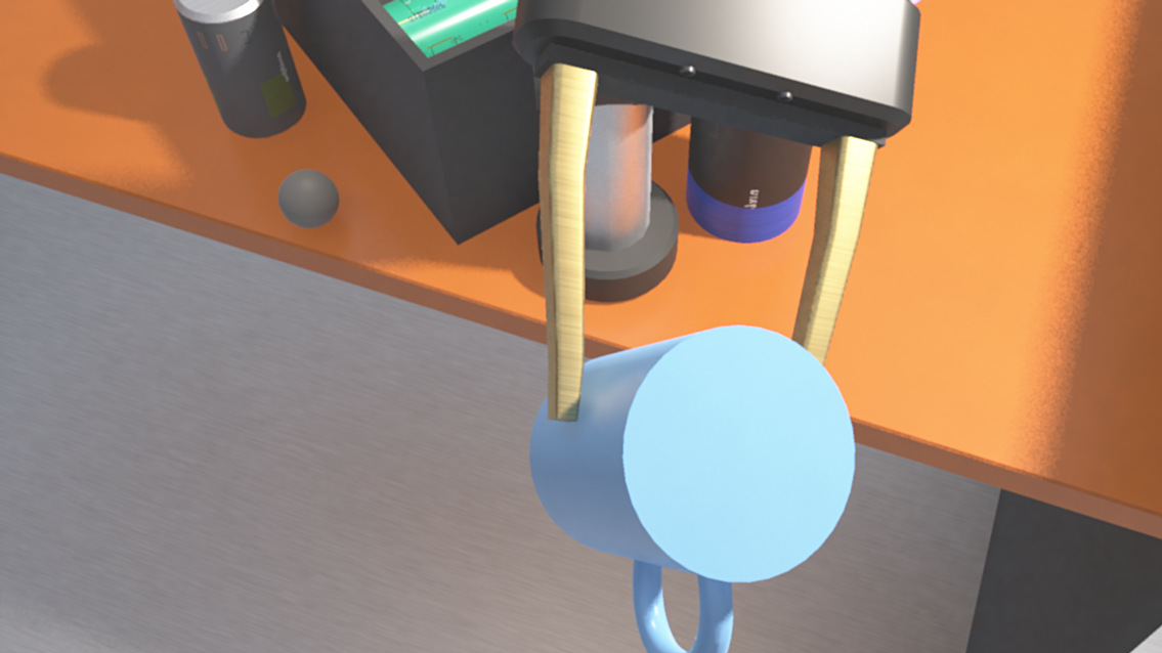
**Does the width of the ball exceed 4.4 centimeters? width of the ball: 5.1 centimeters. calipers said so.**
yes

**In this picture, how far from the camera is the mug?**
38.5 centimeters

